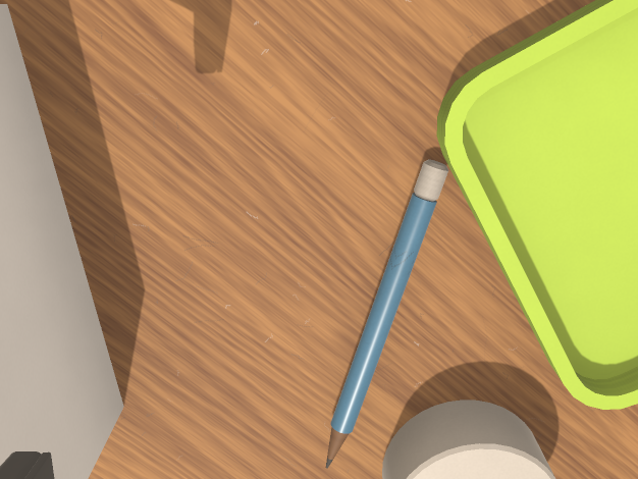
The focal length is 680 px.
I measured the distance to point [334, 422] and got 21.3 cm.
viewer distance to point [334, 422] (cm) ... 21.3
